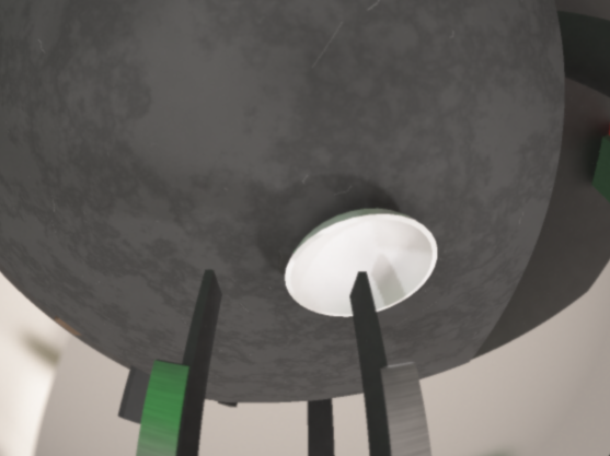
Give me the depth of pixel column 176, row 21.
7 centimetres
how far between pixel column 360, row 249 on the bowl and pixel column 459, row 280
12.3 centimetres
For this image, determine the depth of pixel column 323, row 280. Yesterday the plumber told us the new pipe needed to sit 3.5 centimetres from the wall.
17 centimetres
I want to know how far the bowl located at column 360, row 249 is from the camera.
15.9 centimetres
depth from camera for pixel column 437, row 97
9.9 centimetres
